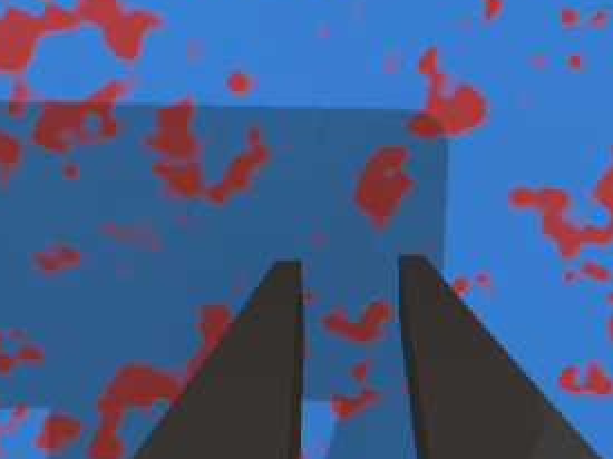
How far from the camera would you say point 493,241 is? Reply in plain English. The distance from the camera to point 493,241 is 10.9cm.
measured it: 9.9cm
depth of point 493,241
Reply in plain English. The distance between the lens and point 493,241 is 9.9cm.
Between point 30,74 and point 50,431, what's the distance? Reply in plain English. Point 30,74 and point 50,431 are 3.6cm apart.
